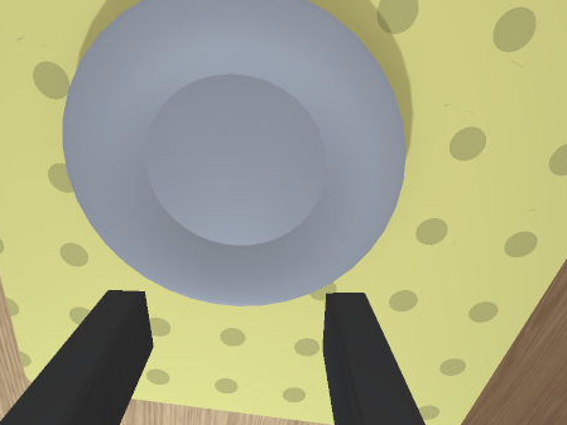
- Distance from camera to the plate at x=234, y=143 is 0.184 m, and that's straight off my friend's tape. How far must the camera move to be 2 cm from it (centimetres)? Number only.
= 16.4
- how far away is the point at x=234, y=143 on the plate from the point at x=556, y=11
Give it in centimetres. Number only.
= 15.6
